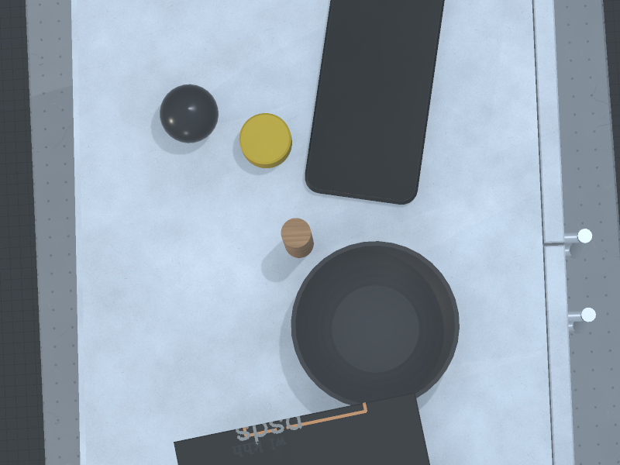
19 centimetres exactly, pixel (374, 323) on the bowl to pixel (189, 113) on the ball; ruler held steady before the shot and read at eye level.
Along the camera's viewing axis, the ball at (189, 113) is 171 centimetres out.
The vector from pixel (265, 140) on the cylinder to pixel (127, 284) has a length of 14 centimetres.
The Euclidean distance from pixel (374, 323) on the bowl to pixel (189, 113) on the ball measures 19 centimetres.
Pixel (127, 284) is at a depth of 173 centimetres.
